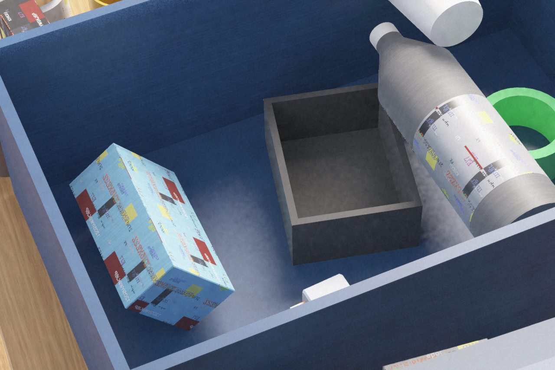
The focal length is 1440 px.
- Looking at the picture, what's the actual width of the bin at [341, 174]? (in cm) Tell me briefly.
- For the bin at [341, 174], the width is 14 cm.
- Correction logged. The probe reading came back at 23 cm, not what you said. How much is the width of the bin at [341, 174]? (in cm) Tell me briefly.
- Measured across, the bin at [341, 174] comes to 23 cm.
